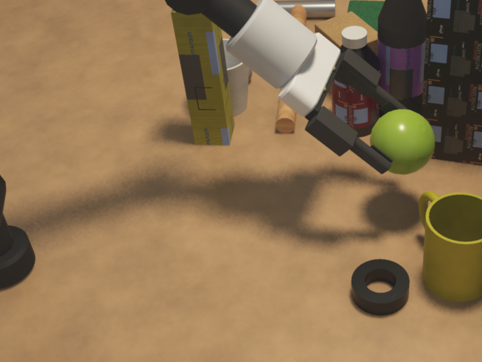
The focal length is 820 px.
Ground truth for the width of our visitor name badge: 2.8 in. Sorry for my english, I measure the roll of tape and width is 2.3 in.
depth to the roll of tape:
32.6 in
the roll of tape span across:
2.3 in
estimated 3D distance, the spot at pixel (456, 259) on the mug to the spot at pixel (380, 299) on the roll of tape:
3.5 in
